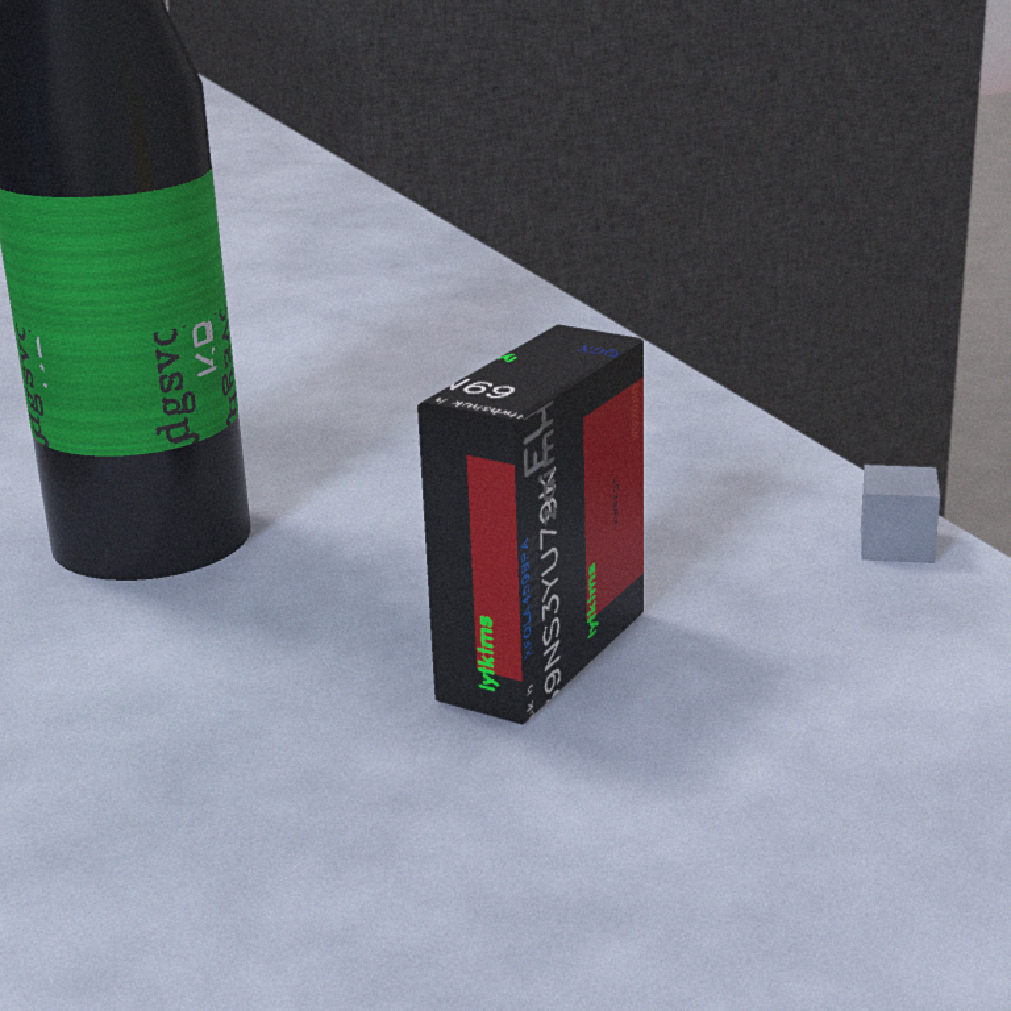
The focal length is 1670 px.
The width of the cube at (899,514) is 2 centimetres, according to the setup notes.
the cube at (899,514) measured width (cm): 2
